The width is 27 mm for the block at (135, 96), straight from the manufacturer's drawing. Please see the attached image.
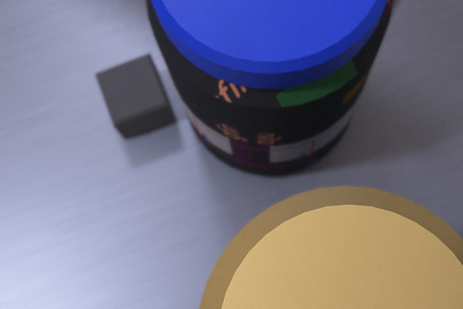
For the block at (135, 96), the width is 27 mm.
